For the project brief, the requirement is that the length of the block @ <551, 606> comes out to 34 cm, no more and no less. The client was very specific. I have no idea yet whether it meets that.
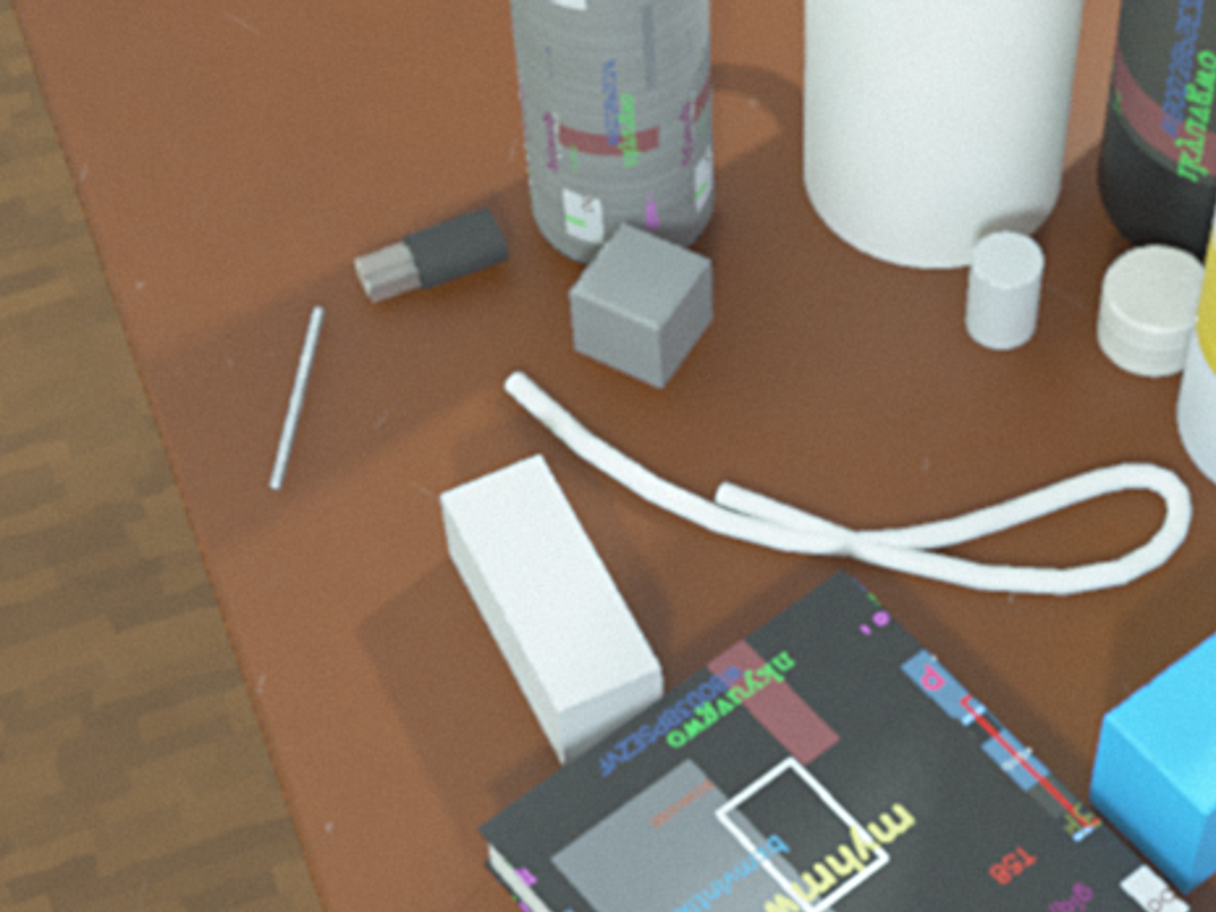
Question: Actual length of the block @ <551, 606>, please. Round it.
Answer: 8 cm

